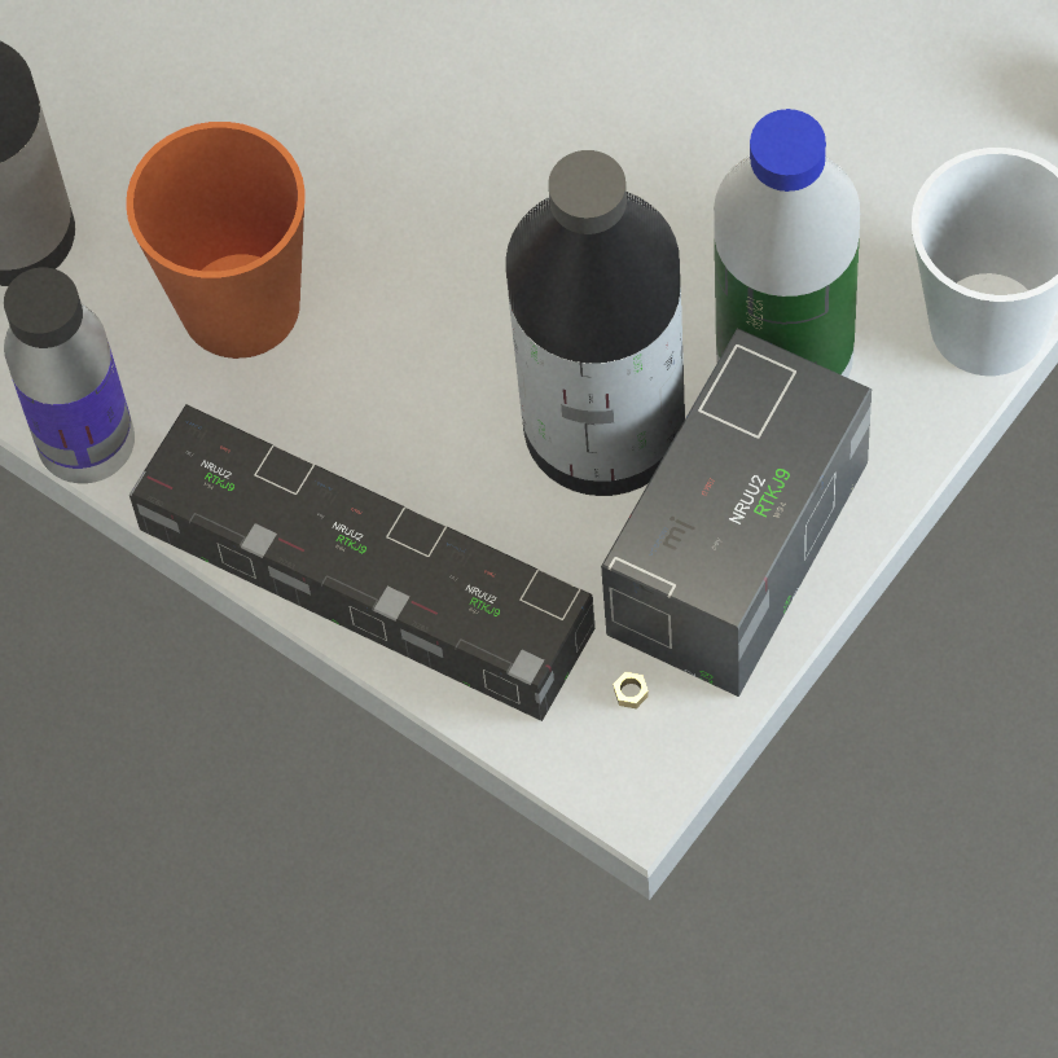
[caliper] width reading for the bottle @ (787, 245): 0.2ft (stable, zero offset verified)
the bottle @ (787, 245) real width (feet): 0.2
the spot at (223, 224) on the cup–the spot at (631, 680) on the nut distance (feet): 0.9
